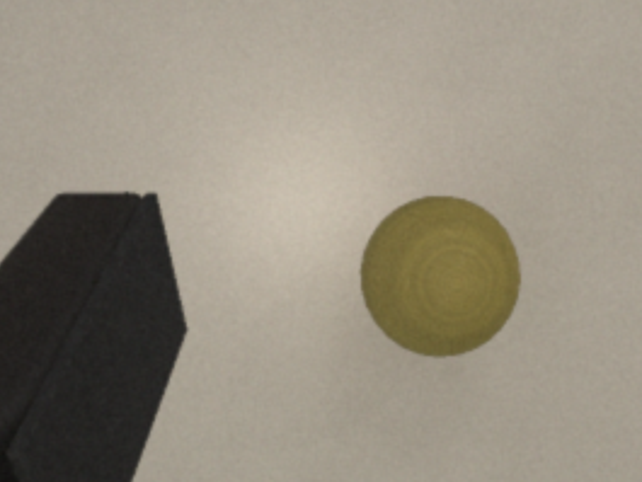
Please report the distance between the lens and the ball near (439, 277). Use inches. 7.4 in.
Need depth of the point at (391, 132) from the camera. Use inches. 8.9 in.
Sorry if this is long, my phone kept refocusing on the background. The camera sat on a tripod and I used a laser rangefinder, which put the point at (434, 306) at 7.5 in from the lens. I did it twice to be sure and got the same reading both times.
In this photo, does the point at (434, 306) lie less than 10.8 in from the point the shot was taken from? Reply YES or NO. YES.
